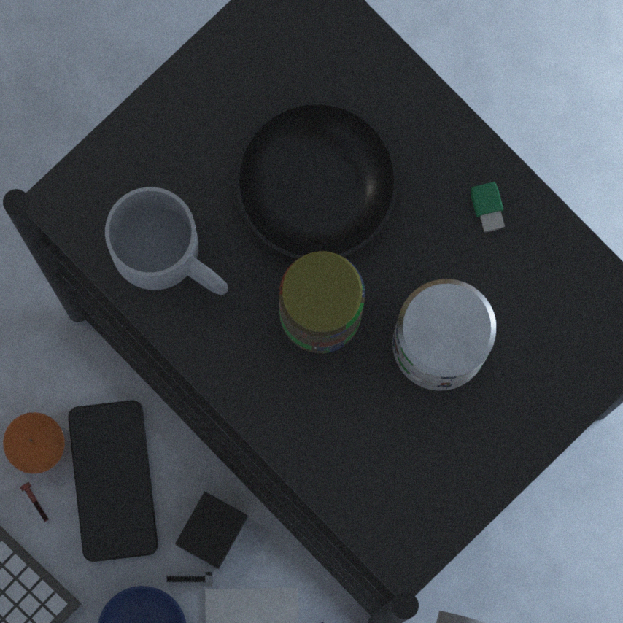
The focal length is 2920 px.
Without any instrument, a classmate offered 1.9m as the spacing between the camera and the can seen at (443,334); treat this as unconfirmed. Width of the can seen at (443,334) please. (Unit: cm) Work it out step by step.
Distance from the camera ~ 218.1 cm
Opposite edges: (399, 313), (486, 356)
Span in pixels = sqrt((486 - 399)**2 + (356 - 313)**2) = 97 px
True span = distance from the camera * span in pixels / focal length = 218.1 * 97 / 2920 = 7.2 cm
